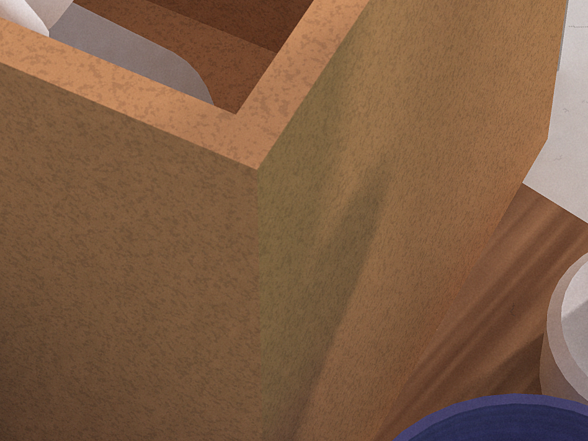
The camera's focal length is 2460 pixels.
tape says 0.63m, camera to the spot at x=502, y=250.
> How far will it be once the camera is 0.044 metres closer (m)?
0.586 metres
